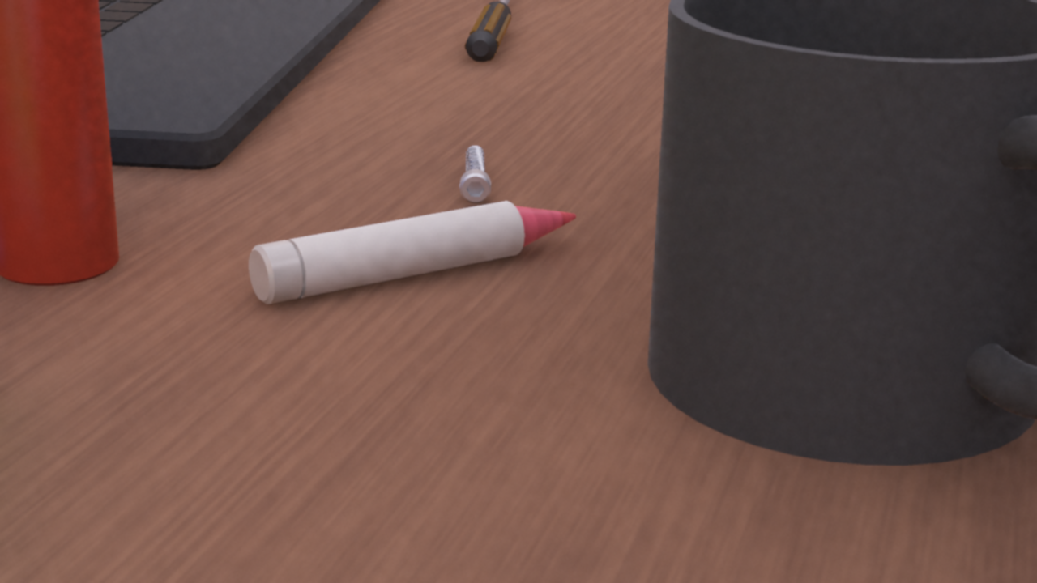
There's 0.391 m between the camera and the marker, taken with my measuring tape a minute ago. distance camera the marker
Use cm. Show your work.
Depth = 39.1 cm, as given
No estimate is needed, so the answer is 39.1 cm.
